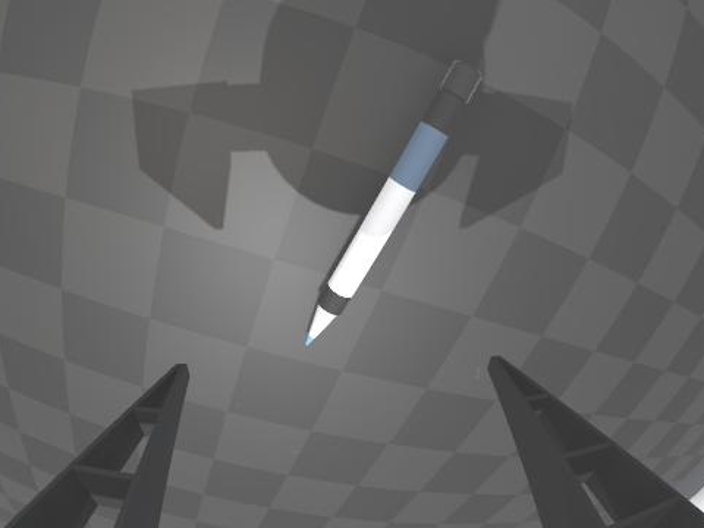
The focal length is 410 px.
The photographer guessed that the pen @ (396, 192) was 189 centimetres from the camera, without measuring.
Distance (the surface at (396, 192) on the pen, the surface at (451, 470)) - 19 centimetres
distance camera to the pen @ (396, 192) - 14 centimetres
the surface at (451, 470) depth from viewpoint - 23 centimetres
